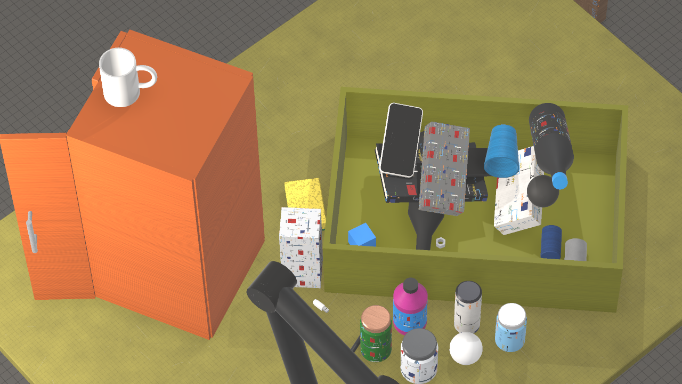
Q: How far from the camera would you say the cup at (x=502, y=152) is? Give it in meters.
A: 5.25 meters
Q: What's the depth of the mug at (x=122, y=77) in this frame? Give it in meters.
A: 4.72 meters
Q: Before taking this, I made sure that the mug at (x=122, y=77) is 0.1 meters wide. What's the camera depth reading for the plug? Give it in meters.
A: 5.09 meters
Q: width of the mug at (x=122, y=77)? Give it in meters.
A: 0.1 meters
